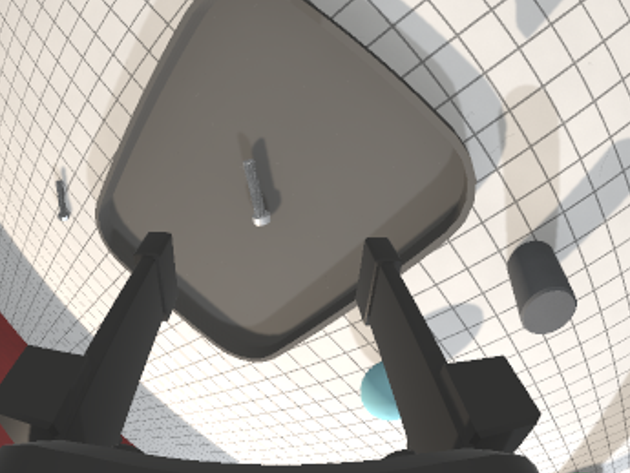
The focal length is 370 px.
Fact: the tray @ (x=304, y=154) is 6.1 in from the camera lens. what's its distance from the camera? 6.1 in
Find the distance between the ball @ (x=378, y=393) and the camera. About 7.1 in
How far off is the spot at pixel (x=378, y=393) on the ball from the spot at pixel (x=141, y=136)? About 7.3 in
